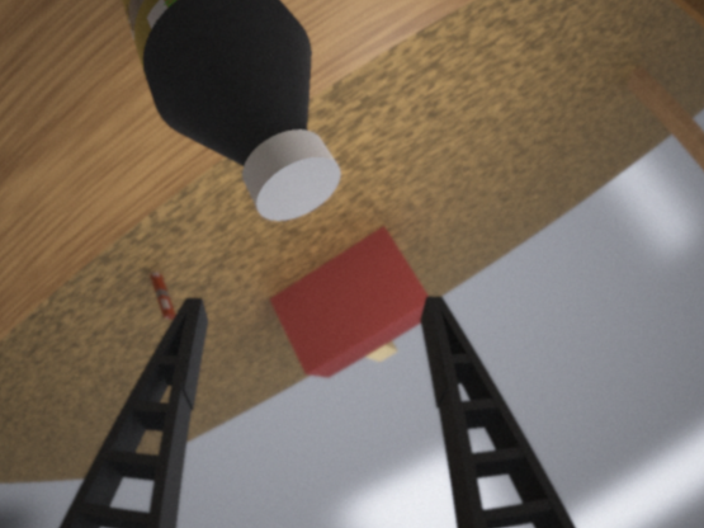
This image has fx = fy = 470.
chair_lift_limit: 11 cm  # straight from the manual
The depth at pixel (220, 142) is 15.5 cm.
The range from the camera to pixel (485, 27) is 160.5 cm.
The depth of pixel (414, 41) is 151.1 cm.
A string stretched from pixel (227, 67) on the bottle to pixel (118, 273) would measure 189.6 cm.
